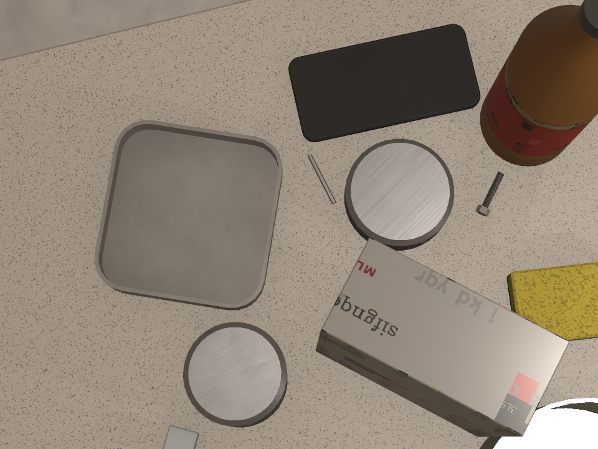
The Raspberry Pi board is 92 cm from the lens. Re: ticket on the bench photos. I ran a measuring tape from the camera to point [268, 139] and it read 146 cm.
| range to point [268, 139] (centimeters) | 146 |
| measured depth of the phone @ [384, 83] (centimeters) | 145.8 |
